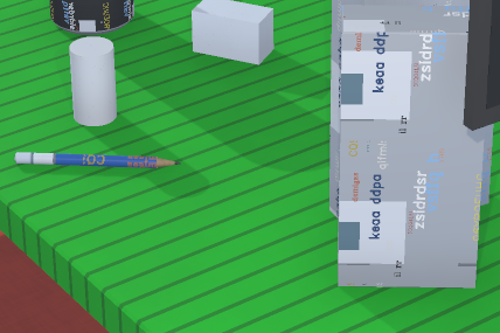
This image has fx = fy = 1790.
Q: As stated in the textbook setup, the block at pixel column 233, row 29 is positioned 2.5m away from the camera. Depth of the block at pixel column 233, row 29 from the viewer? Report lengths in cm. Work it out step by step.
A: Depth = 250.0 cm (given)
There's nothing to calculate: the depth is 250.0 cm.
